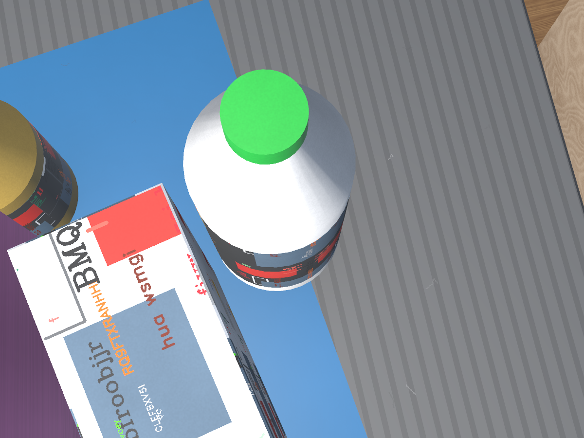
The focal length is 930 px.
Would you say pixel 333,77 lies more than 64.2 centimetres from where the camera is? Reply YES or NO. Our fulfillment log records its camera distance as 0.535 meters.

NO

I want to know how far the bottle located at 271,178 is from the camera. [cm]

approximately 33.8 centimetres

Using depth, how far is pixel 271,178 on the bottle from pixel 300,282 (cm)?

approximately 16.4 centimetres

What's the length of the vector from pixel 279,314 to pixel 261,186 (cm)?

approximately 17.8 centimetres

